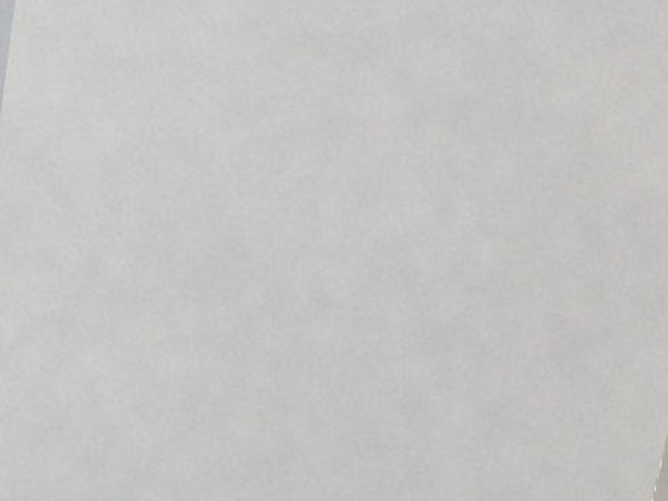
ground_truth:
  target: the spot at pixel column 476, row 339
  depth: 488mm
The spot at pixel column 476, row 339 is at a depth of 488mm.
